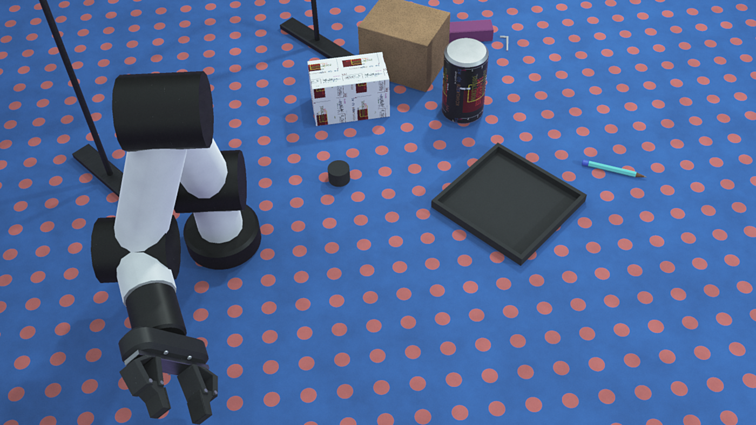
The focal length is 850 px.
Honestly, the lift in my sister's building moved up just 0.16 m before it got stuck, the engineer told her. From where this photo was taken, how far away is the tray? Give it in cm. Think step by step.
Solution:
Real span ≈ 16.3 cm
Endpoints: (464, 171), (554, 231)
Span in pixels = √((554 - 464)² + (231 - 171)²) = 108 px
Distance = focal length × real span / span in pixels = 850 × 16.3 / 108 = 128.3 cm
